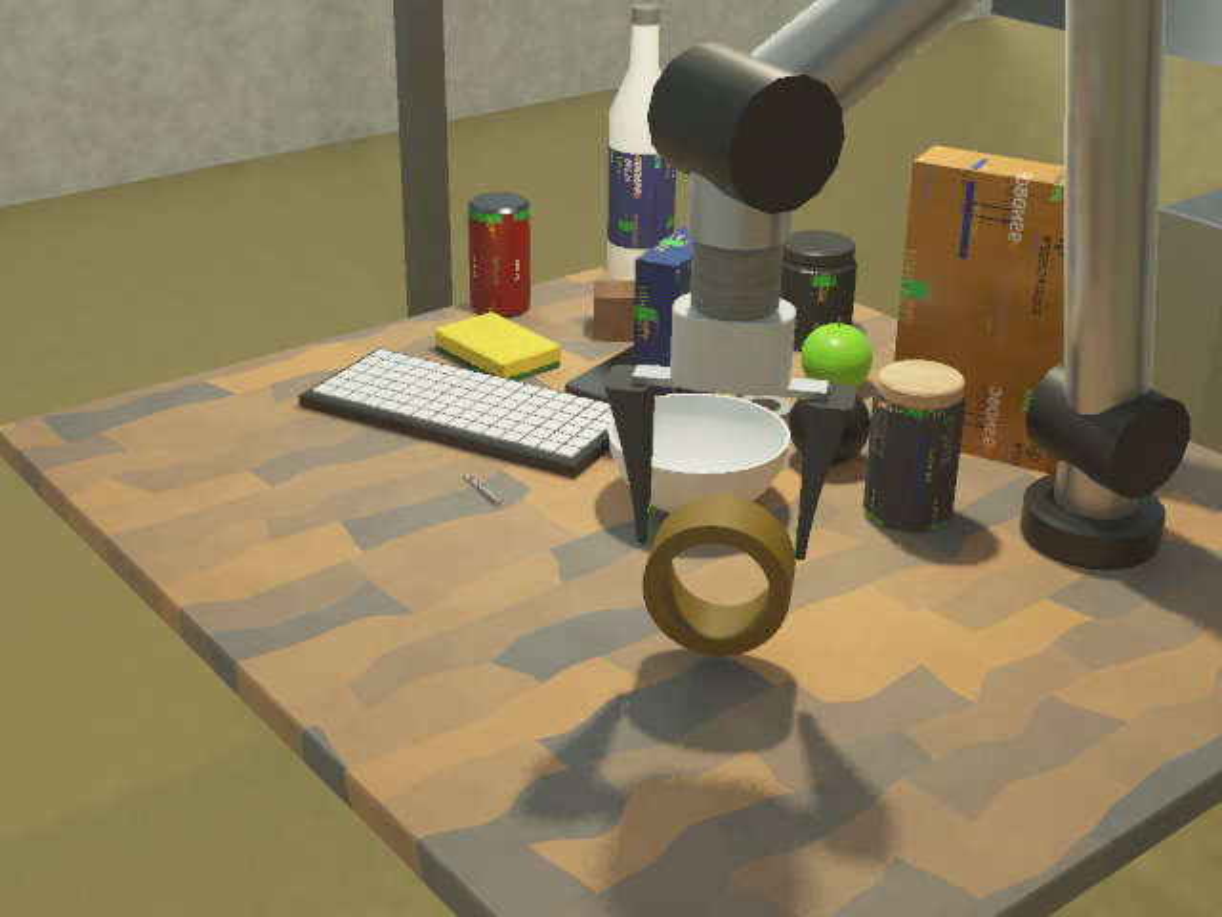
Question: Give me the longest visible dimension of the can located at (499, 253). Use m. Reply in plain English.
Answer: Around 0.13 metres long.

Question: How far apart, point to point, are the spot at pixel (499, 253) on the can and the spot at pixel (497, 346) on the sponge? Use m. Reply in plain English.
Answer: 0.14 metres or so.

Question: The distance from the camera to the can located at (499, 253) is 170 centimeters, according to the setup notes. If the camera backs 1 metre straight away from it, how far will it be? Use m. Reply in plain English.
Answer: Going by the figure you gave, it's 2.7 metres.

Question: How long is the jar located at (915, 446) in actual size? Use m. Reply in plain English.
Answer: 0.14 metres end to end.

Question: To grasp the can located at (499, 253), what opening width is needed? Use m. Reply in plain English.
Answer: 0.06 metres

